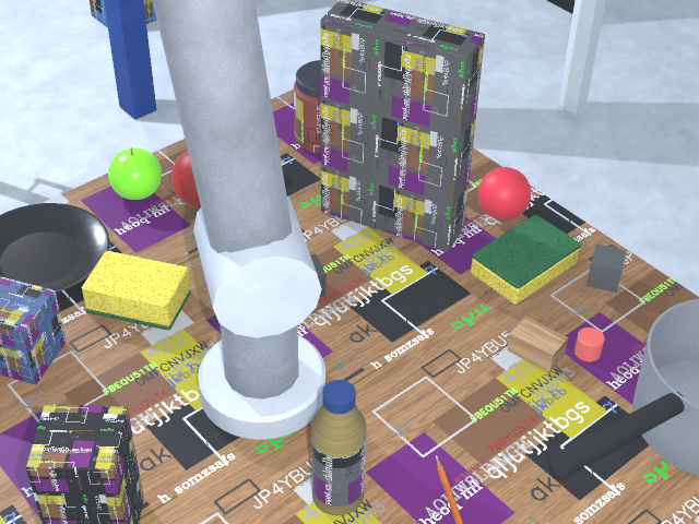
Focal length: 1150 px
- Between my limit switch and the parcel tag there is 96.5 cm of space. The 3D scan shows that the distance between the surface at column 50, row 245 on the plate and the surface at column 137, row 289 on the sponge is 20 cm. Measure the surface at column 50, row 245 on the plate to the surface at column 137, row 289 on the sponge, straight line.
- 20 cm.
